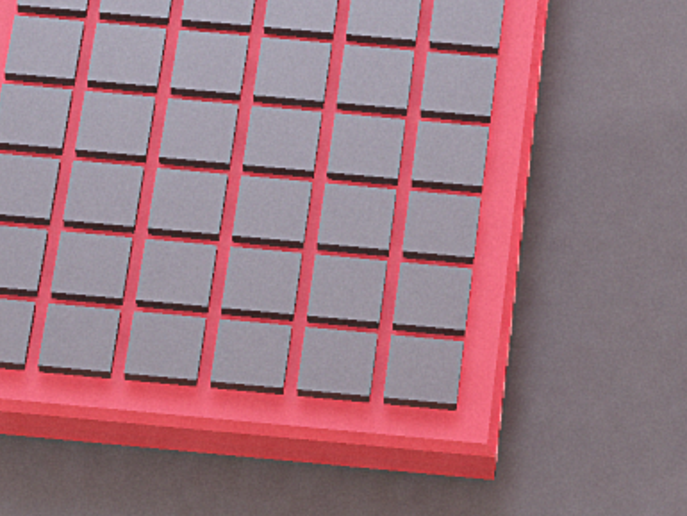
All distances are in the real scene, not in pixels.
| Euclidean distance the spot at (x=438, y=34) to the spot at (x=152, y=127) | 6.9 cm |
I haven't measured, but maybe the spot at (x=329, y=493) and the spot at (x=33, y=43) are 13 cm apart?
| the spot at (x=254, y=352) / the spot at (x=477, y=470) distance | 5.5 cm |
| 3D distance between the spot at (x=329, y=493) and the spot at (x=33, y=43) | 12.9 cm |
